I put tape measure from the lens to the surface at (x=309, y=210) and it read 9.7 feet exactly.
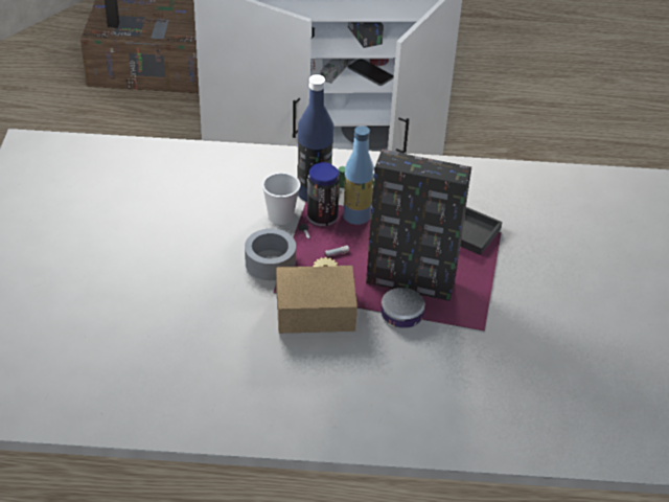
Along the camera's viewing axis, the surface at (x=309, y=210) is 9.7 feet out.
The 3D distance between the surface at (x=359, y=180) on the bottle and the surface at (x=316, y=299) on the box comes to 1.2 feet.
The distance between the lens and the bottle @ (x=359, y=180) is 9.5 feet.
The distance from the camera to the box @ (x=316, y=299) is 8.8 feet.
